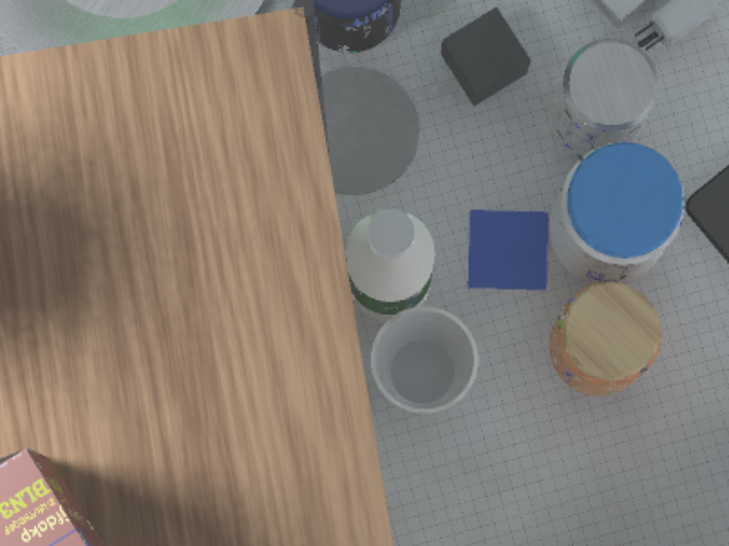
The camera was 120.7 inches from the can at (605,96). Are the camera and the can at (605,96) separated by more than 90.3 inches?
yes

